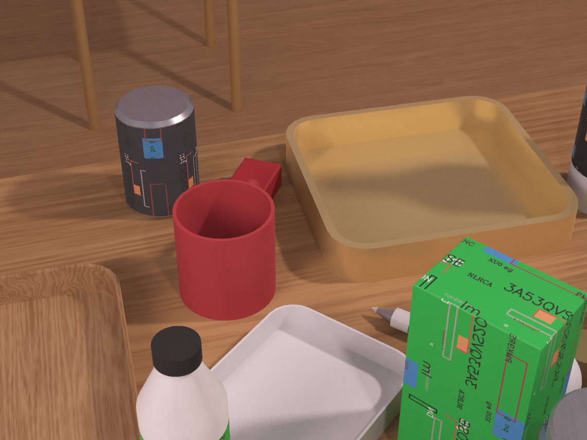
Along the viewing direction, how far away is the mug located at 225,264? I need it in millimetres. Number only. 804
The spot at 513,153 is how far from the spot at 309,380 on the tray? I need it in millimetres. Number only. 383
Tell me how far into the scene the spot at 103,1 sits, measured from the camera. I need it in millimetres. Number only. 3181
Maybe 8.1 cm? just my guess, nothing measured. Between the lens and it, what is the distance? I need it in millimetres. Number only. 3181
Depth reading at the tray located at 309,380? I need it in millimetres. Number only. 784
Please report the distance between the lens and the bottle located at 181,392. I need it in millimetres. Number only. 587
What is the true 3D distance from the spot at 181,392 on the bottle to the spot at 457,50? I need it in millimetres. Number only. 2480
